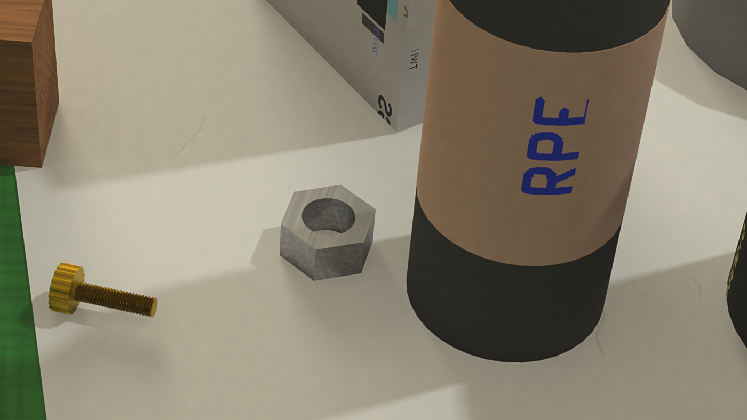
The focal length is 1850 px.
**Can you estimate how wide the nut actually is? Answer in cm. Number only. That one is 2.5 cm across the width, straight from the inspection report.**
2.5

